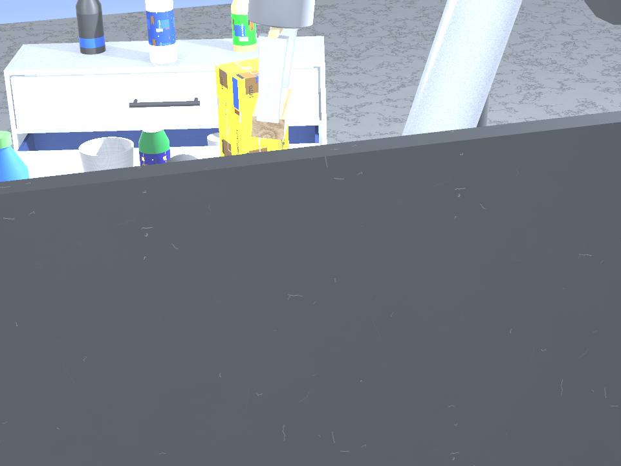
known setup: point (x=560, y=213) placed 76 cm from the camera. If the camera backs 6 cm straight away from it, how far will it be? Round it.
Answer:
That would be 82 cm.
